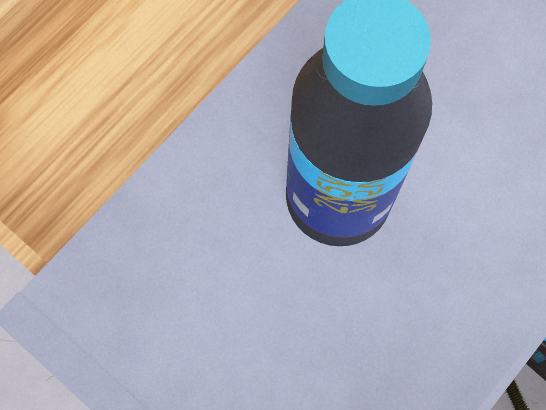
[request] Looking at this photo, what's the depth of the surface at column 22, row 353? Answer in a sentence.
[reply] It's roughly 27 inches from the lens.
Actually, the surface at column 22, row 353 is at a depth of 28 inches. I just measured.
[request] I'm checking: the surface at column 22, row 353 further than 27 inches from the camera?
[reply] Yep
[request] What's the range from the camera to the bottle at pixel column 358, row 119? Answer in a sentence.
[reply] The camera is 11 inches from the bottle at pixel column 358, row 119.
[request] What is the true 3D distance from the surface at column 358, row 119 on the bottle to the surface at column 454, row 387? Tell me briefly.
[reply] Straight line: 6 inches.
